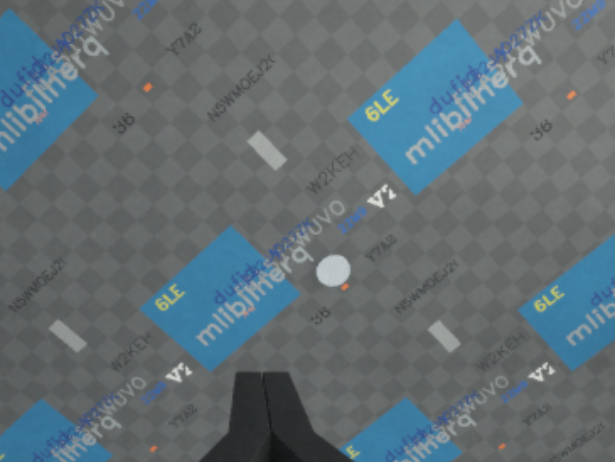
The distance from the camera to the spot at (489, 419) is 44 cm.
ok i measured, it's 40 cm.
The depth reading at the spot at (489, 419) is 40 cm.
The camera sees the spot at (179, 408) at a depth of 36 cm.
